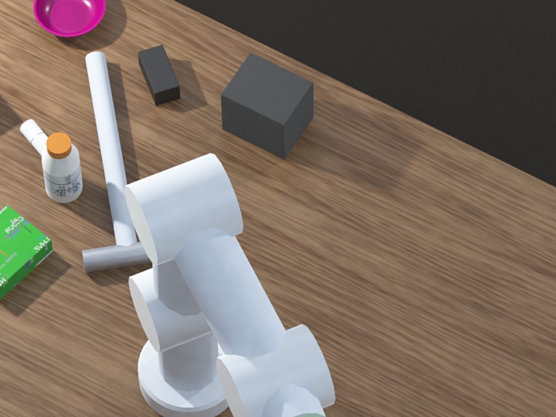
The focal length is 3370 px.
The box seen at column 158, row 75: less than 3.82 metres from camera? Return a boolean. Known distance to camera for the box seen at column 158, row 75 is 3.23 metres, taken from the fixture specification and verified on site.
true
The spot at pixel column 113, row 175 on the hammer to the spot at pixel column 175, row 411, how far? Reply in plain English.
0.26 metres
